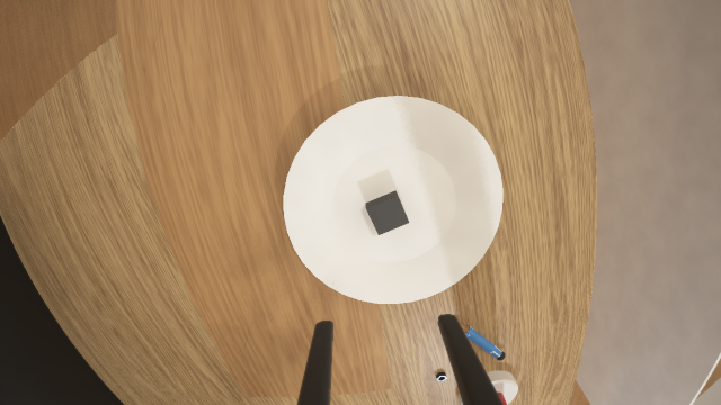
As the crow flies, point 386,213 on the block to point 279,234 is 10.7 centimeters.
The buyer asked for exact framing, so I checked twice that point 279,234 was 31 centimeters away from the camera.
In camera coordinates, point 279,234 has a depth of 31 centimeters.
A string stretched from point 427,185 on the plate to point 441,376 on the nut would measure 26.4 centimeters.
